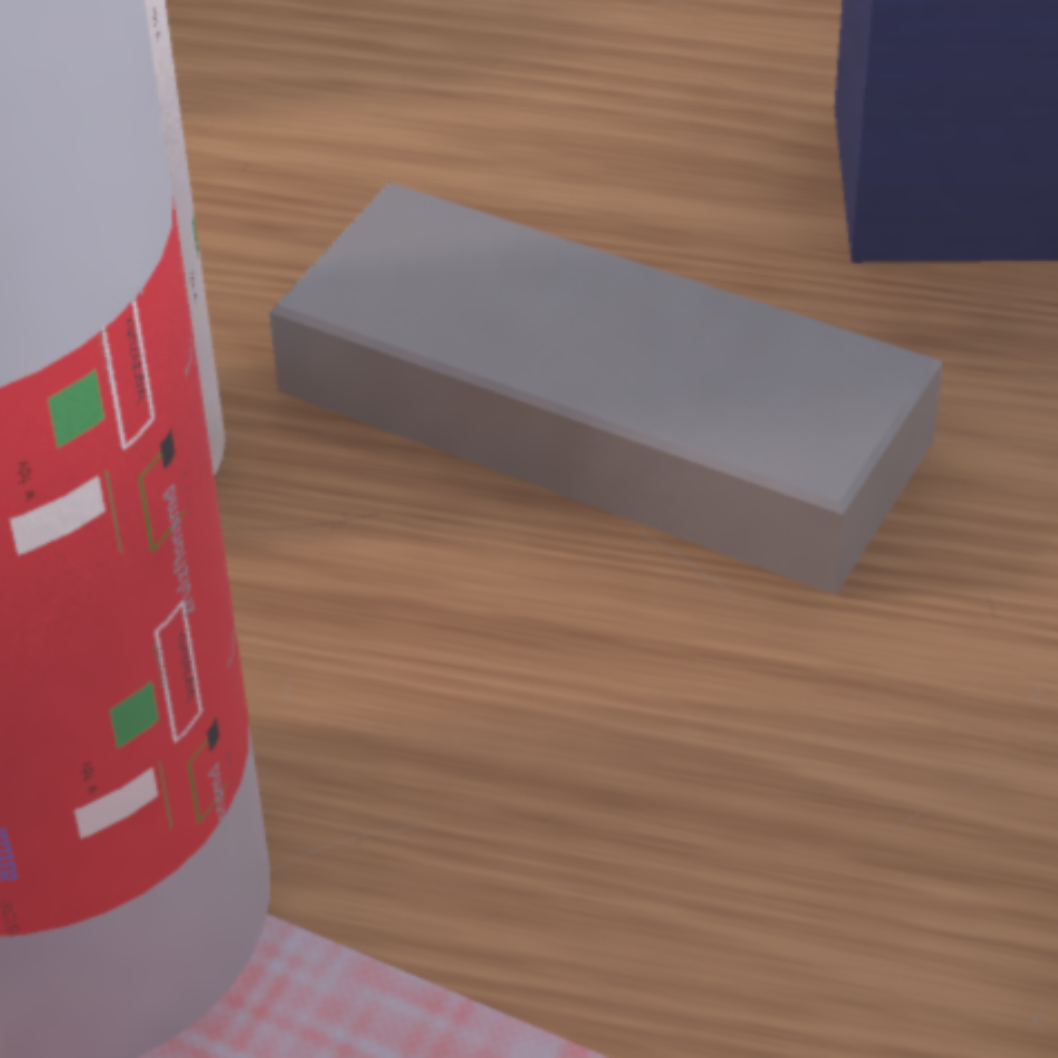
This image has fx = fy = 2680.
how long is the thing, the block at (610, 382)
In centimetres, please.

Maybe 12.9 centimetres.

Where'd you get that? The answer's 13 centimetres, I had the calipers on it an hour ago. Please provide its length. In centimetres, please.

You said it's 13 centimetres.

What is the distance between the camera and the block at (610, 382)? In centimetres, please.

Depth: 52.8 centimetres.

